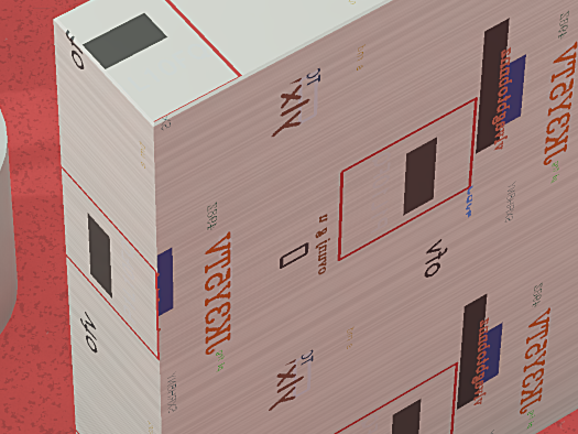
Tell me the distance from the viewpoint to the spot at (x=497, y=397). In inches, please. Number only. 54
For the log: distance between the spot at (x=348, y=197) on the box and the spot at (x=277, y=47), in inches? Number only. 3.5
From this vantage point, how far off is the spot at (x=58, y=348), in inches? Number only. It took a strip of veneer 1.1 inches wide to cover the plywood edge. 56.5
